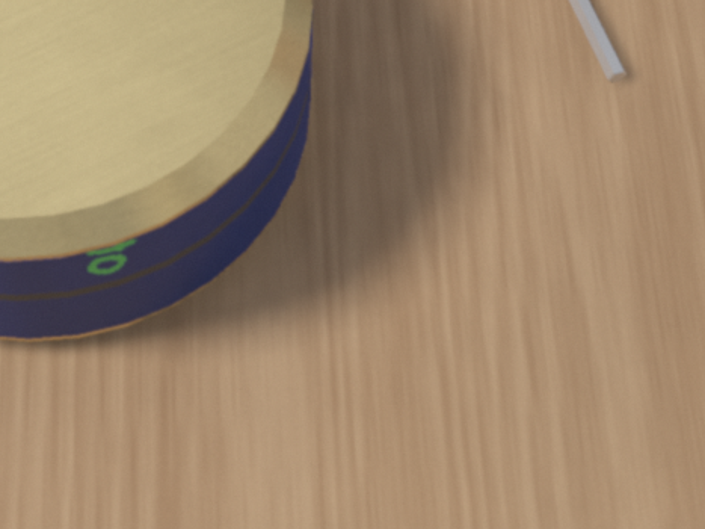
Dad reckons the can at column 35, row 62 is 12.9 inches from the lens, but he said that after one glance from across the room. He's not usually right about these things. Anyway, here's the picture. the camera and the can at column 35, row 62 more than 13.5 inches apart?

Nope

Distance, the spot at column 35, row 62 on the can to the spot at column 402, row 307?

I'd say 2.7 inches.

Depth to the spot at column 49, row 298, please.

Maybe 10.6 inches.

